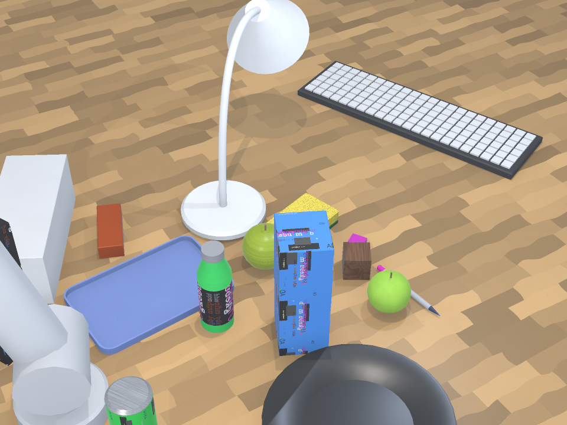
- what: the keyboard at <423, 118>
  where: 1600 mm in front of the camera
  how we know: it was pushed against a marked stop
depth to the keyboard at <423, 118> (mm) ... 1600
